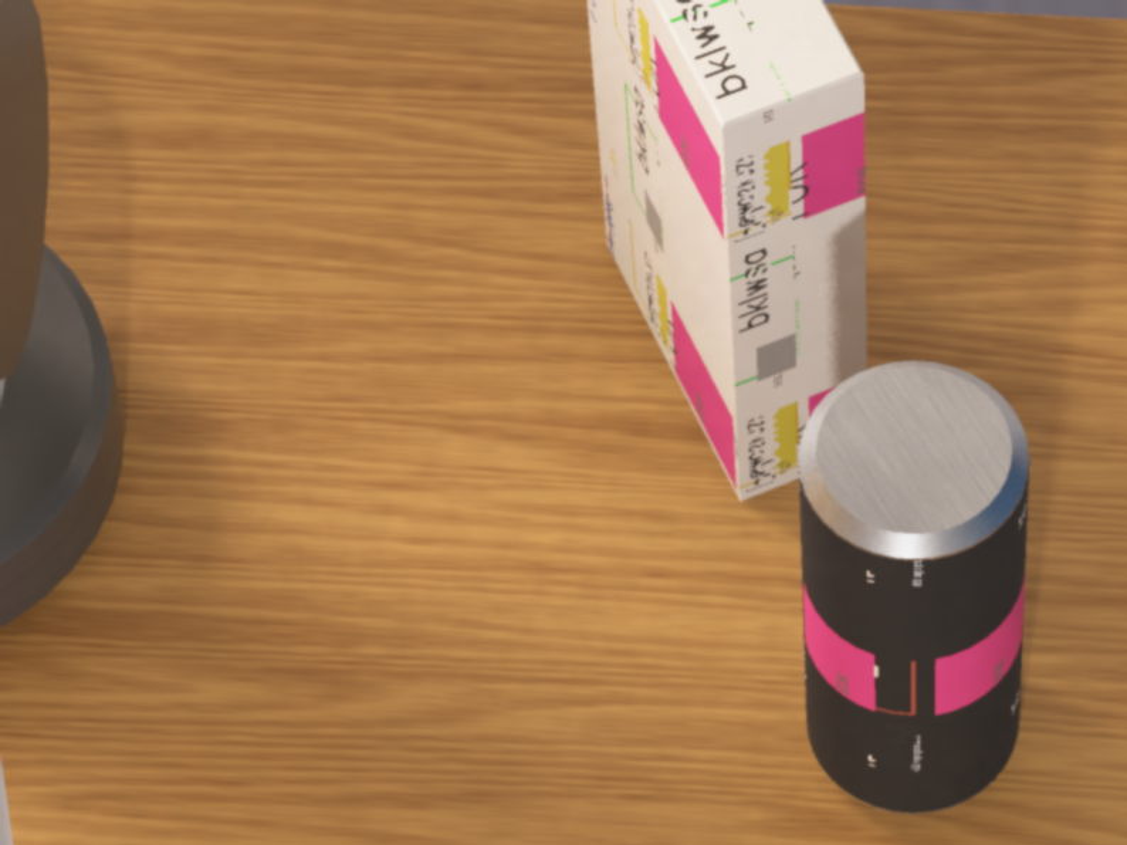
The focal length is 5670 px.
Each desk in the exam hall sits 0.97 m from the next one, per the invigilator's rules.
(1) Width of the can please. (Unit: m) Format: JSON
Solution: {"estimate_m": 0.05}
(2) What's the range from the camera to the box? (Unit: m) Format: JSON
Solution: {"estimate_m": 1.33}
